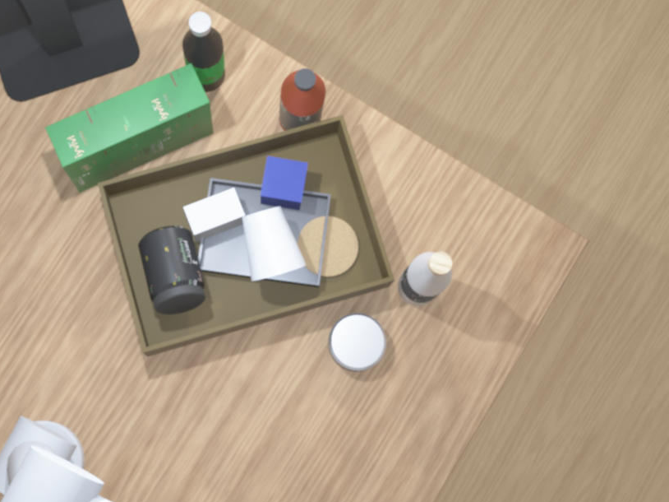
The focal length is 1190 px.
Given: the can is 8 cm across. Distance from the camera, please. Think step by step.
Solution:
Actual span = 8.0 cm, as given
Endpoints: (336, 322), (377, 362)
Span in pixels = √((377 - 336)² + (362 - 322)²) = 57 px
Distance from the camera = focal length × actual span / span in pixels = 1190 × 8.0 / 57 = 167.0 cm
